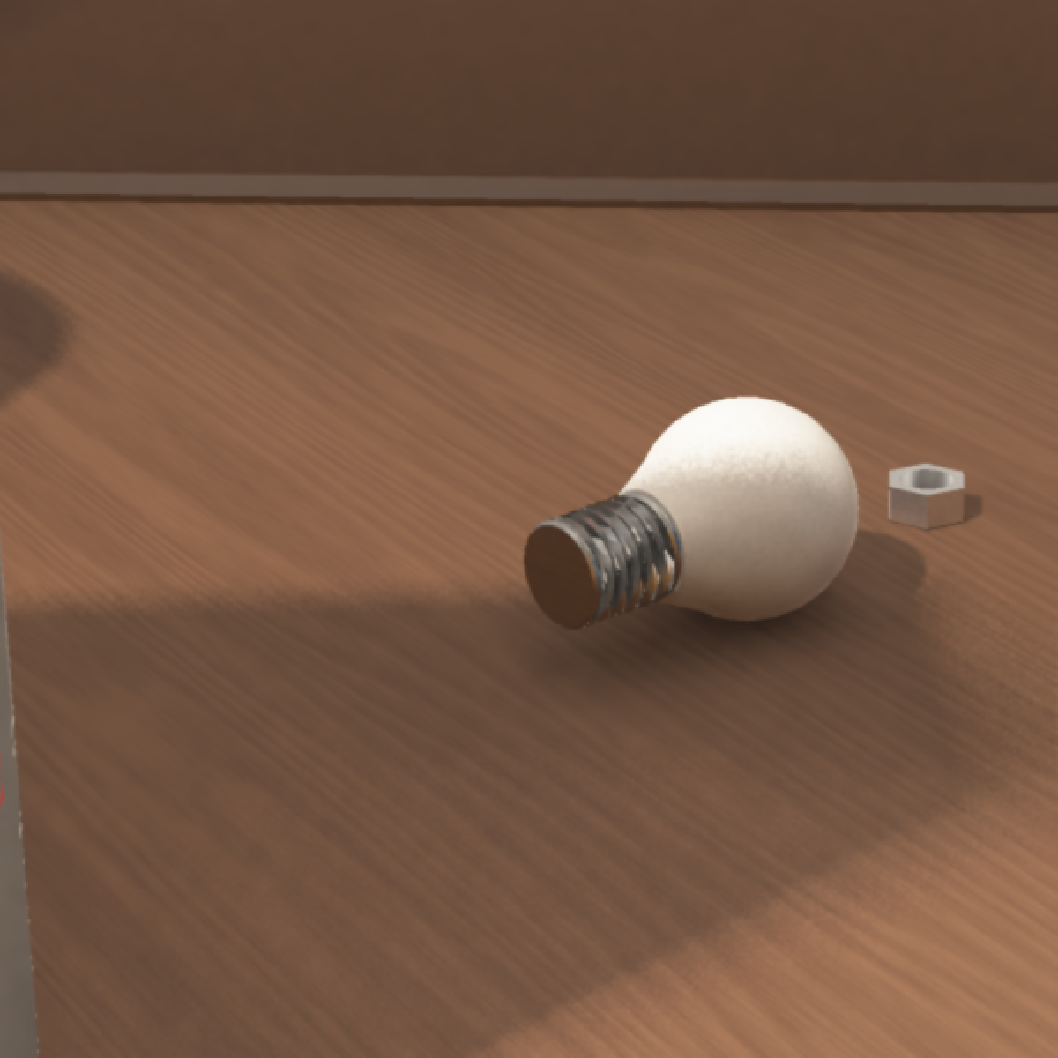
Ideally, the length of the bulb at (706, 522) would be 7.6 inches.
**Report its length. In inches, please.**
1.5

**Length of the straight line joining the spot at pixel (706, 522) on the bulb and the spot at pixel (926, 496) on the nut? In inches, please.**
2

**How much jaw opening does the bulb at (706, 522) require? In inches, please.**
0.9

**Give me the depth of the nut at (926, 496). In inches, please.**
19

